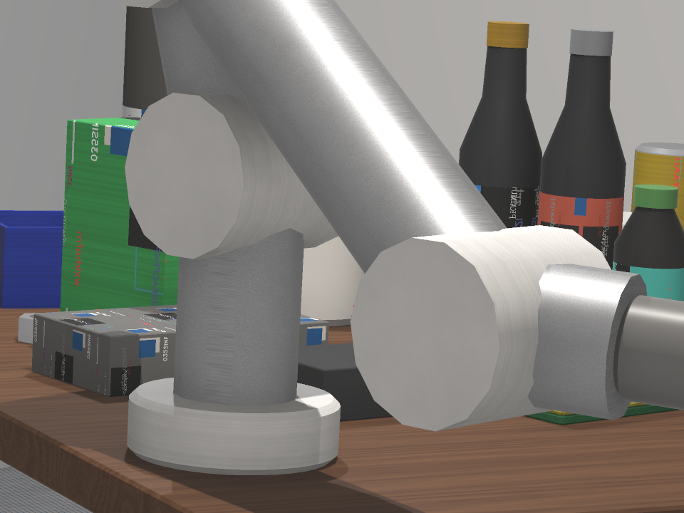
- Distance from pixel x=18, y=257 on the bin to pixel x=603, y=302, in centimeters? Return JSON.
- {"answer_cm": 84}
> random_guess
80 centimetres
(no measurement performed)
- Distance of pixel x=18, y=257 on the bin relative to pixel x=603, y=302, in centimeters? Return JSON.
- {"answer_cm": 84}
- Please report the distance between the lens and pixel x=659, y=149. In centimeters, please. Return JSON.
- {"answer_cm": 231}
